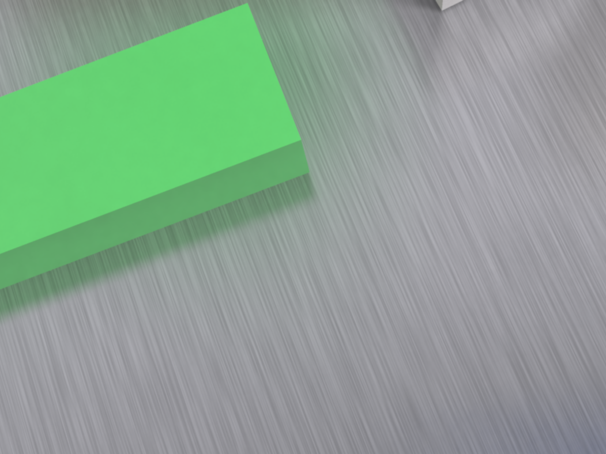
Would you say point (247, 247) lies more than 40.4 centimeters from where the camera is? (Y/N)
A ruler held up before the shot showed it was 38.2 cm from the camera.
N
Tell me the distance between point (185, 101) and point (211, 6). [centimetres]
7.1 centimeters
